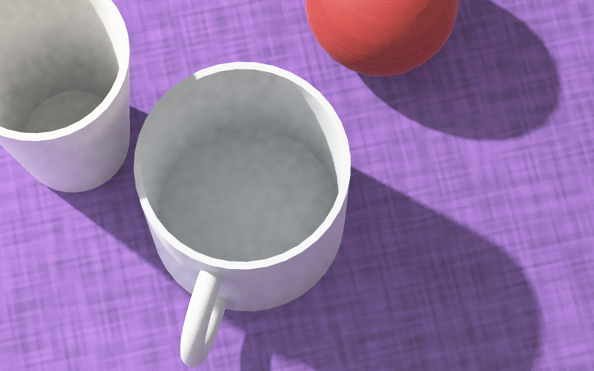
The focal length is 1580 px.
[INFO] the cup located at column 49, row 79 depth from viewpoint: 74 cm
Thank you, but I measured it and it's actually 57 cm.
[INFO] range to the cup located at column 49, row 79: 57 cm
